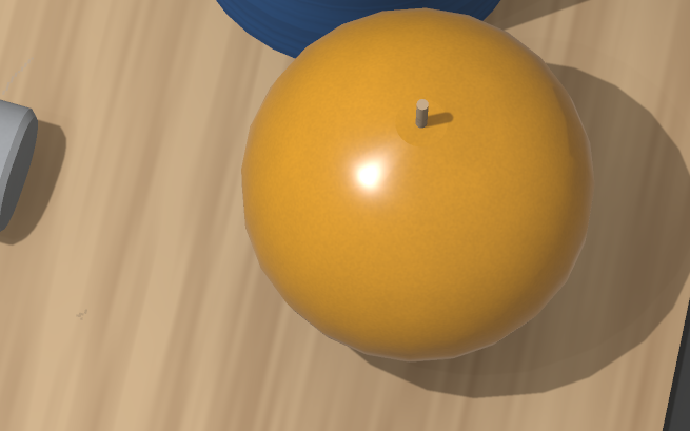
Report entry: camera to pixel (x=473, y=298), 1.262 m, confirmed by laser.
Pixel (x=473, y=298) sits 1.262 m from the camera.
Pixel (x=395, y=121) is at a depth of 1.255 m.
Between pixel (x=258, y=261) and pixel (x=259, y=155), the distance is 0.034 m.
